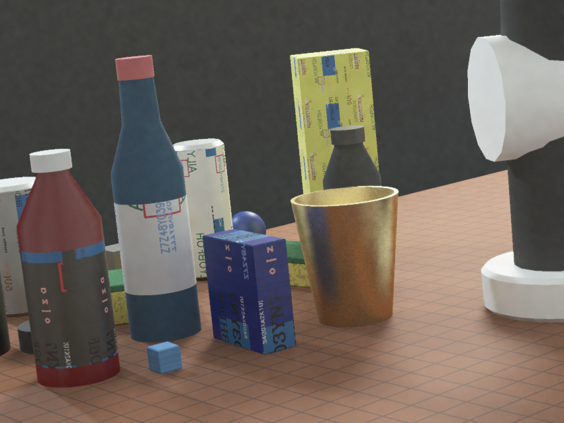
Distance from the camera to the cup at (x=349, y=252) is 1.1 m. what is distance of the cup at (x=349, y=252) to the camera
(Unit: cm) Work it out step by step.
Distance ≈ 110.0 cm (your figure)
Answer: 110.0 cm
